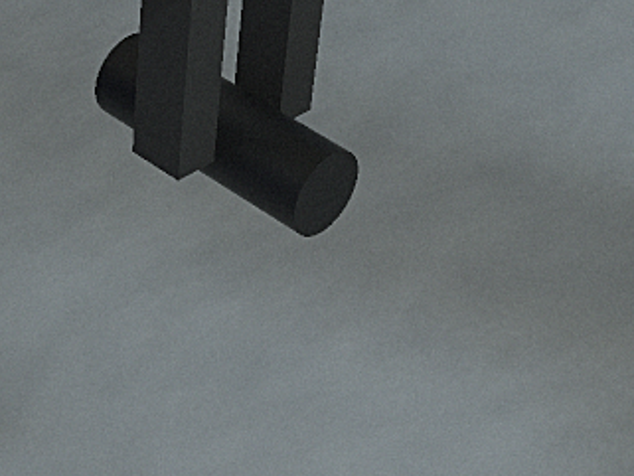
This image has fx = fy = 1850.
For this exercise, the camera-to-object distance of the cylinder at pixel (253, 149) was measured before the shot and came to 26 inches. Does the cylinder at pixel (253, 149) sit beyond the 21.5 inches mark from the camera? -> yes
